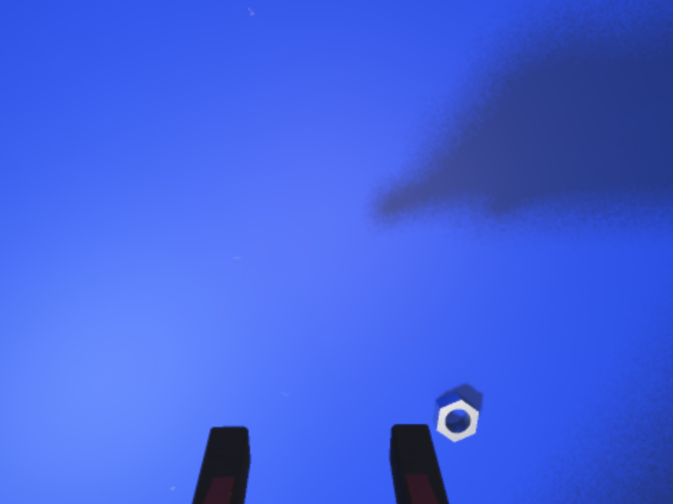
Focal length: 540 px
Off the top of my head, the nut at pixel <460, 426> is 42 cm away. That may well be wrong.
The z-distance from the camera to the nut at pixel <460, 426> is 22.3 cm.
